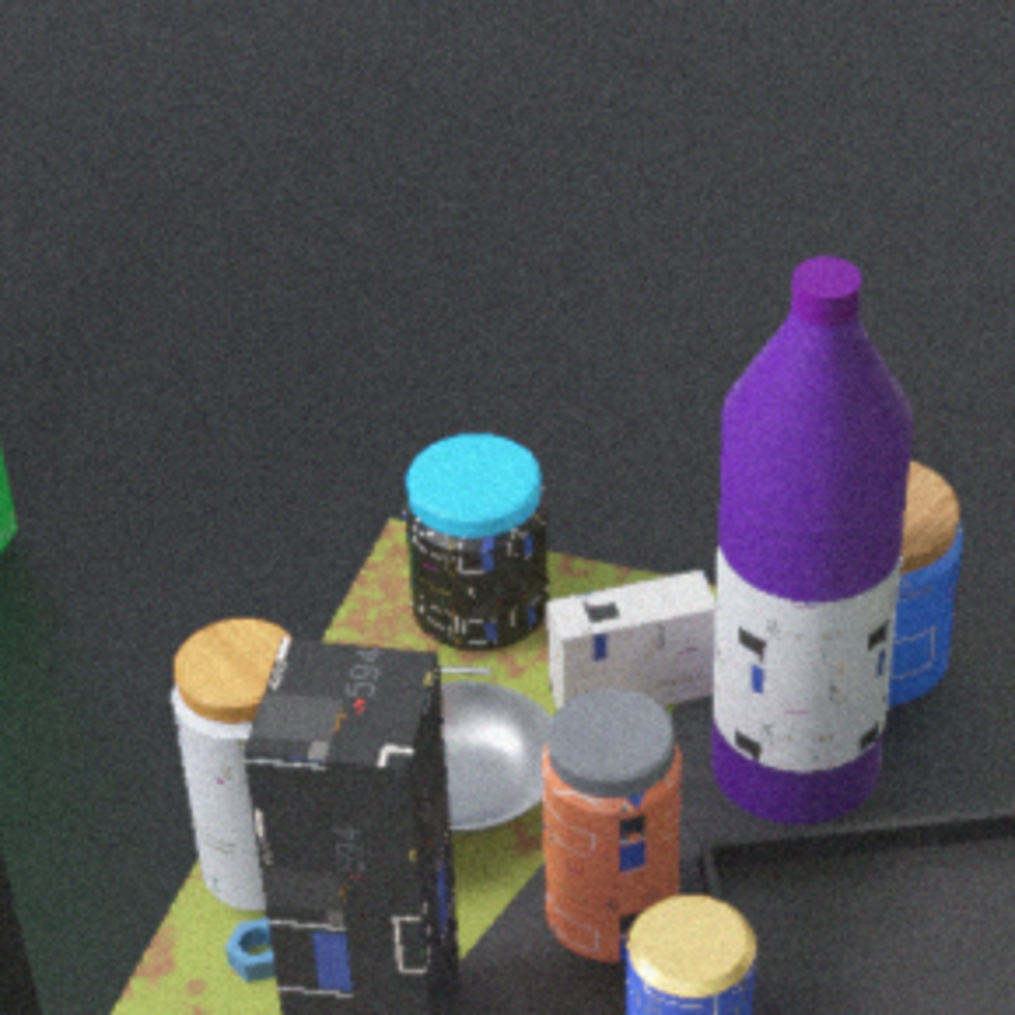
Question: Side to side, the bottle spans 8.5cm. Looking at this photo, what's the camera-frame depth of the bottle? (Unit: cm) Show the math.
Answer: Real size = 8.5 cm (your figure)
Edge pixels: (719, 537), (900, 543)
Size in pixels = √((900 − 719)² + (543 − 537)²) = 181 px
Focal length ≈ 2520 px
Depth = focal length × real size ÷ size in pixels = 2520 × 8.5 ÷ 181 = 118.3 cm
